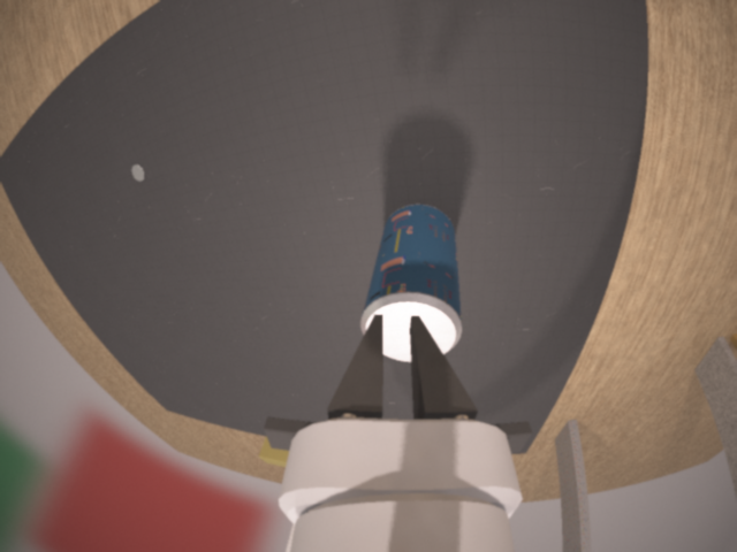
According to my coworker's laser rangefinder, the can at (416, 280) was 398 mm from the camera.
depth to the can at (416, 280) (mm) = 398
